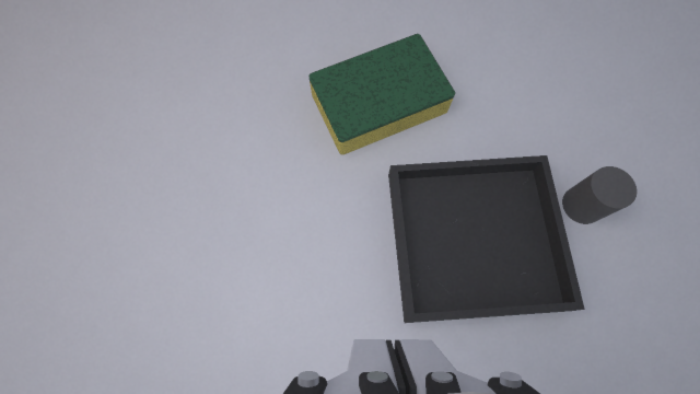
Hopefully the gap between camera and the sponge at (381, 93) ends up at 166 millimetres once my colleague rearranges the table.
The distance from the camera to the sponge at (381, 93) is 317 millimetres.
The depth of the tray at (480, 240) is 306 millimetres.
